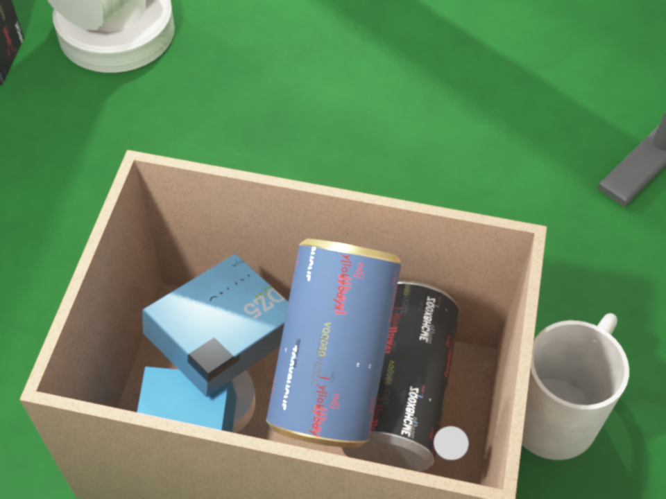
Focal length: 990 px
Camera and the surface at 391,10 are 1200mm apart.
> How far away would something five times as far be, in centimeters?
600 cm
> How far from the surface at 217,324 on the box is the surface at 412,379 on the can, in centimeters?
16.6 cm
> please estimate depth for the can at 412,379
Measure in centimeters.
76.3 cm
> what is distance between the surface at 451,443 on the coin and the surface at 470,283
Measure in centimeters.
15.9 cm
